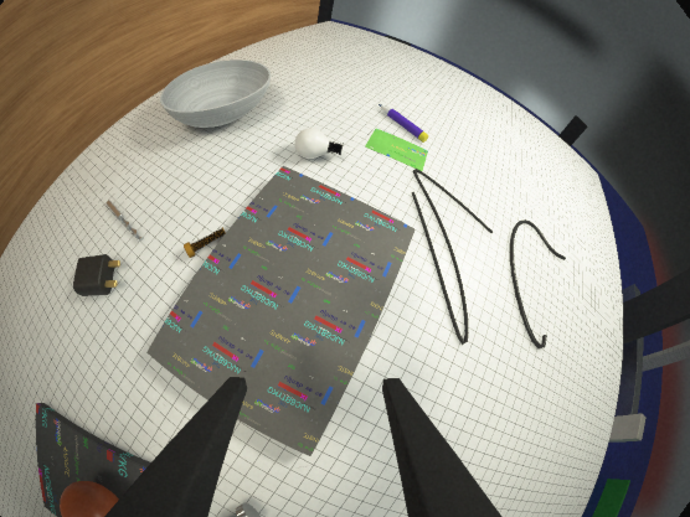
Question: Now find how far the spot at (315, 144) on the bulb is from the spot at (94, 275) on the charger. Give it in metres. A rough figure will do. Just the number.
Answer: 0.28

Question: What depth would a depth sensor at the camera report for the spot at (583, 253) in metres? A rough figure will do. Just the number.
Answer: 0.35

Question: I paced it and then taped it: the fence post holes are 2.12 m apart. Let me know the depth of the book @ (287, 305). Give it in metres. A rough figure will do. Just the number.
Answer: 0.21

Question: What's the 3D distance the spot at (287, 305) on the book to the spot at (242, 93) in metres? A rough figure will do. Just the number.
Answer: 0.35

